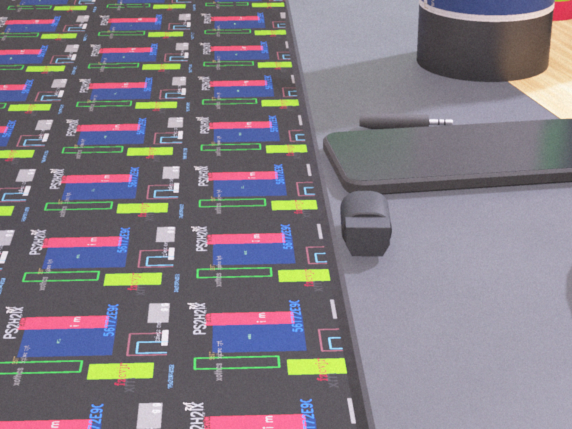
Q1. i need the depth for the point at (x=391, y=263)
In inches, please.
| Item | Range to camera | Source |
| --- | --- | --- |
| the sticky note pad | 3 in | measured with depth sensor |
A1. 22 in

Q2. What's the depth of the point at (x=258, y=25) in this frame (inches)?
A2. 162 in

